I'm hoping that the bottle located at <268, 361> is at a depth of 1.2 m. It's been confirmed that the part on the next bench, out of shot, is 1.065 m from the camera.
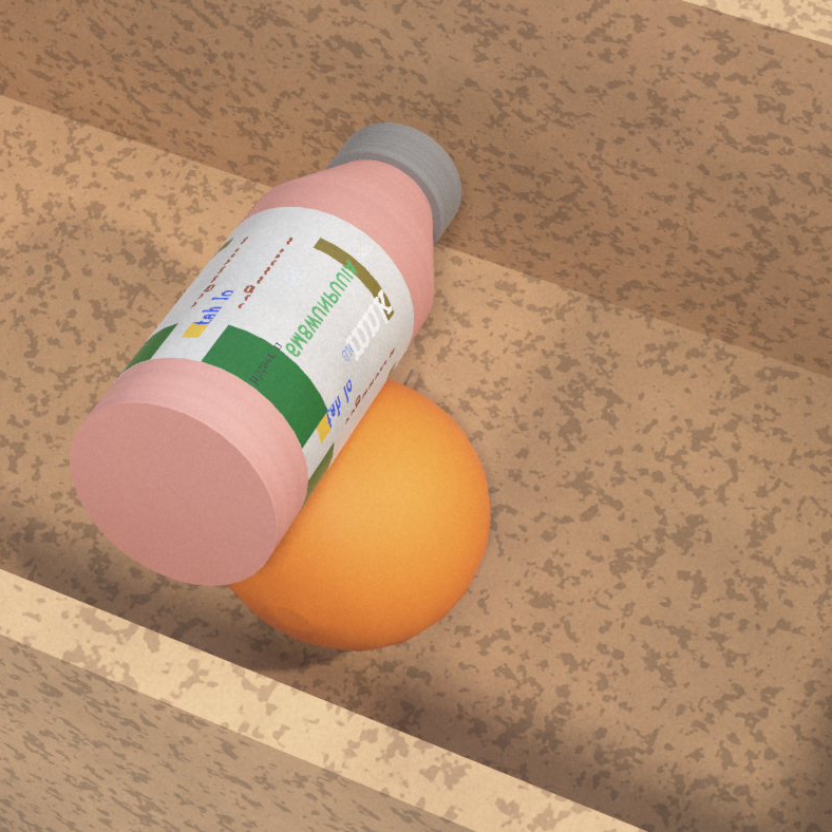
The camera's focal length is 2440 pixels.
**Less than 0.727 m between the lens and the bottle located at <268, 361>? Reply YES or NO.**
YES

